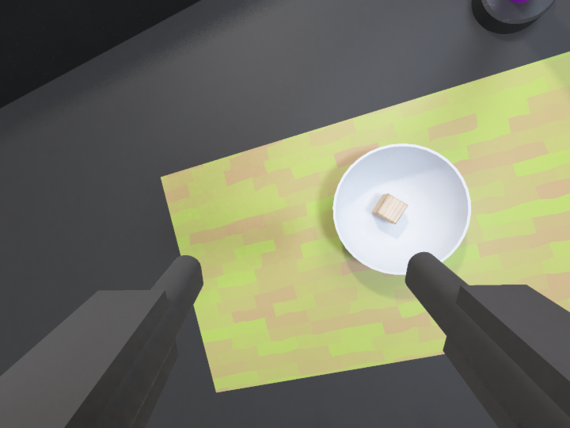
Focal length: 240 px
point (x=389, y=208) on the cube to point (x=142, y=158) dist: 15.3 in
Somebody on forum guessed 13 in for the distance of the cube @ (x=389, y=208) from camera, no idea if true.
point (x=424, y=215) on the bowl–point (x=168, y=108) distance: 16.5 in
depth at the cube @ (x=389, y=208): 12.4 in
